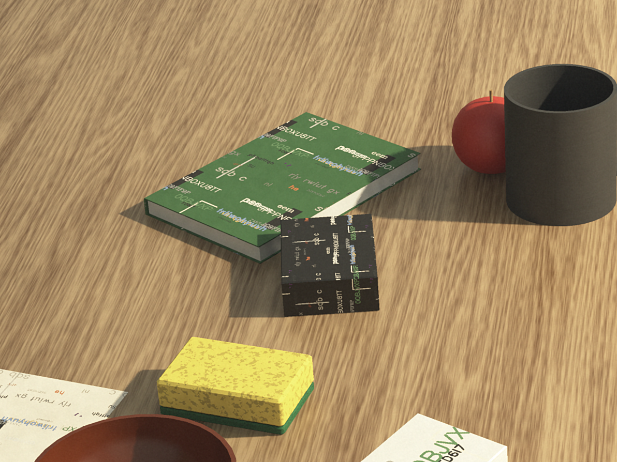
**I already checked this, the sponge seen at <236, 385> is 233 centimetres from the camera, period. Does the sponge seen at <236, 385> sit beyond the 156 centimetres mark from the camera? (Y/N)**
Y

